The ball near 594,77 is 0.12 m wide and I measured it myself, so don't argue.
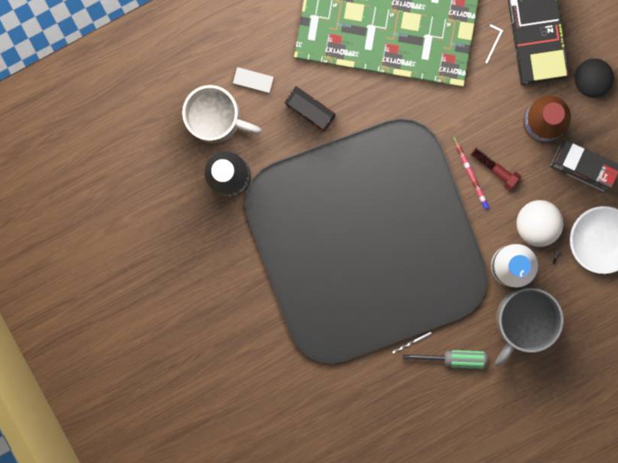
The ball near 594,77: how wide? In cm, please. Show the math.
Actual span ~ 12.0 cm (your figure)
So the width is 12.0 cm.
